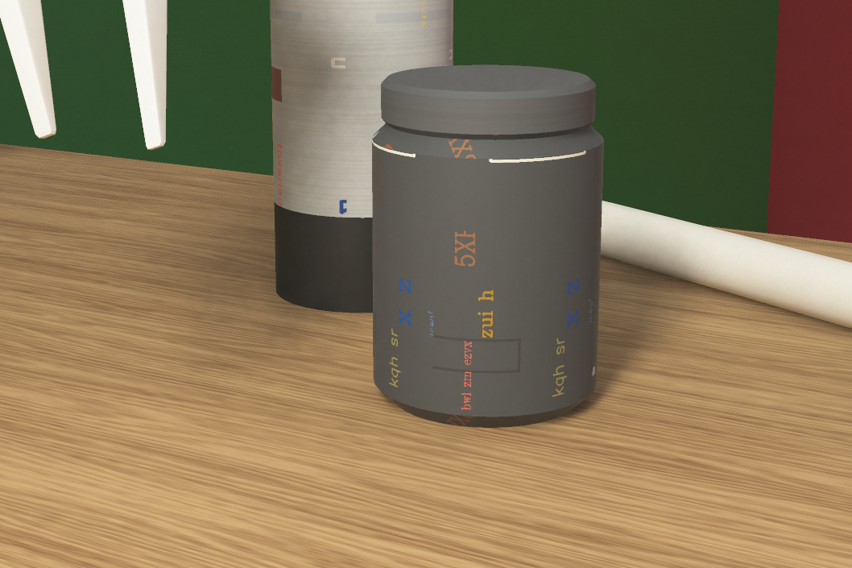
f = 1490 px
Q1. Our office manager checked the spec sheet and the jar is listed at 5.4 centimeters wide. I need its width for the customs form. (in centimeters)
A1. 5.4 cm.

